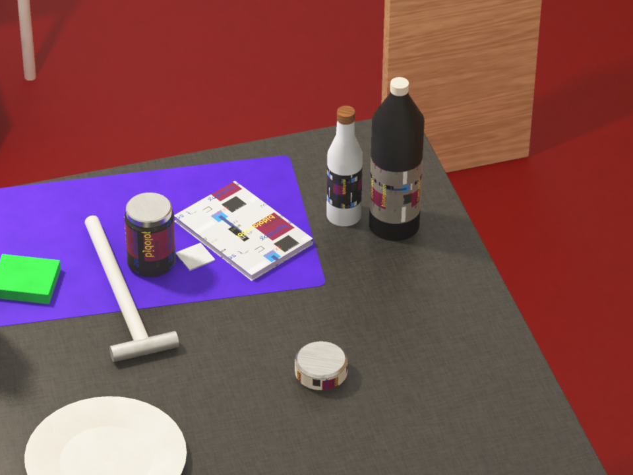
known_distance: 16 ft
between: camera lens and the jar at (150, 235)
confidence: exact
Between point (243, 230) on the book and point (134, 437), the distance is 2 ft.
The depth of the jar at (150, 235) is 16 ft.
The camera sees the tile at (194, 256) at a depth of 16 ft.
